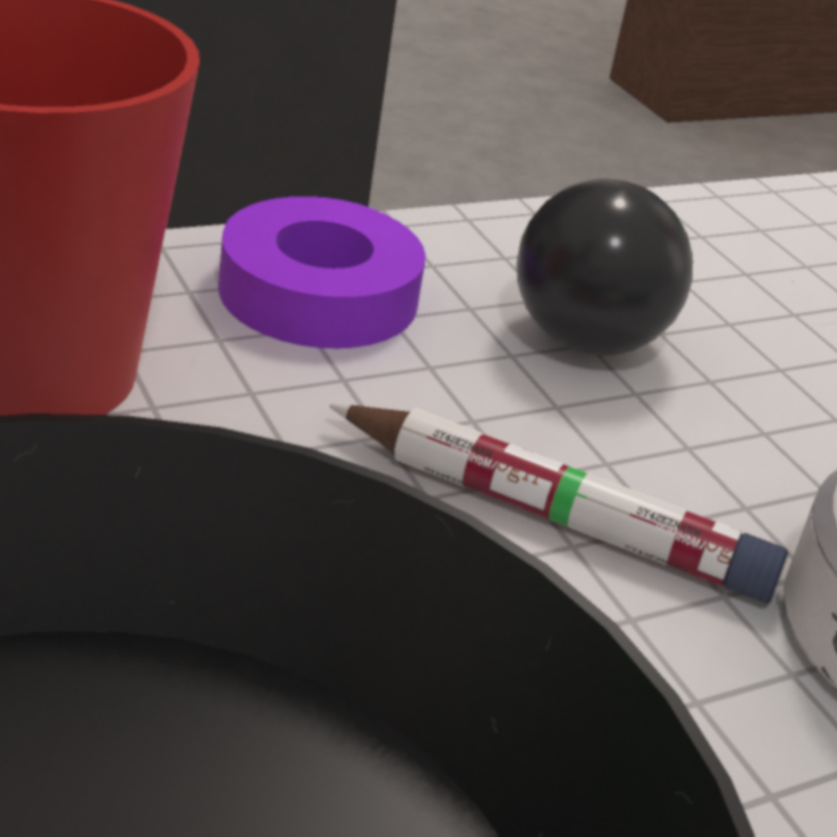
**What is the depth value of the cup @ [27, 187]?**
33.7cm

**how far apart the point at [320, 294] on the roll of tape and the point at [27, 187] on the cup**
11.7cm

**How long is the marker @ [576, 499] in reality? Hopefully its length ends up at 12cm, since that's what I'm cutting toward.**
13.2cm

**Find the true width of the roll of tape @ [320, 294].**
6.3cm

